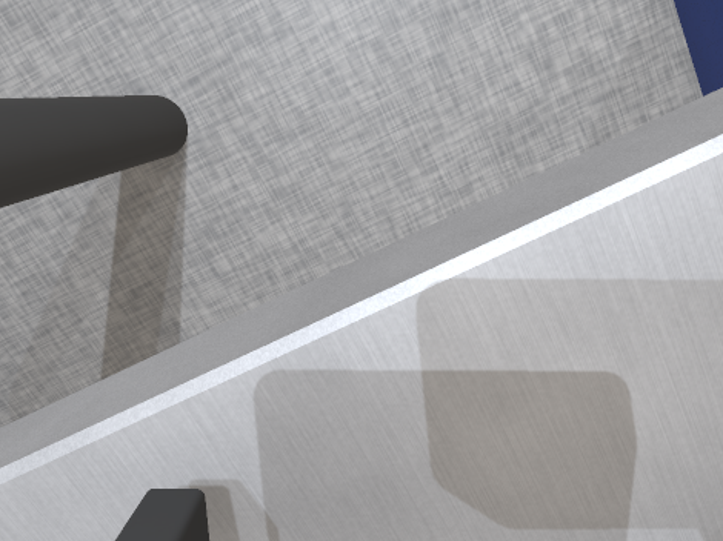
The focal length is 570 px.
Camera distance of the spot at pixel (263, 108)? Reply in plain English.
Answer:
In camera coordinates, the spot at pixel (263, 108) has a depth of 84.2 cm.
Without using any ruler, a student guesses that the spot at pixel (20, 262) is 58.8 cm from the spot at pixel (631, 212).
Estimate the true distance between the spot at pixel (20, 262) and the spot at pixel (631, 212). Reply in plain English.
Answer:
A straight line from the spot at pixel (20, 262) to the spot at pixel (631, 212) would be 102.5 cm long.
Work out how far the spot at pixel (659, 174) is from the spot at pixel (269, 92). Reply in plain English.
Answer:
The vector from the spot at pixel (659, 174) to the spot at pixel (269, 92) has a length of 81.3 cm.
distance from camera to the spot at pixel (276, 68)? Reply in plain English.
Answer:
In camera coordinates, the spot at pixel (276, 68) has a depth of 82.4 cm.
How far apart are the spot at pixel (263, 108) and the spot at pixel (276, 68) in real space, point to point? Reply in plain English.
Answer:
Straight-line distance, the spot at pixel (263, 108) to the spot at pixel (276, 68): 6 cm.
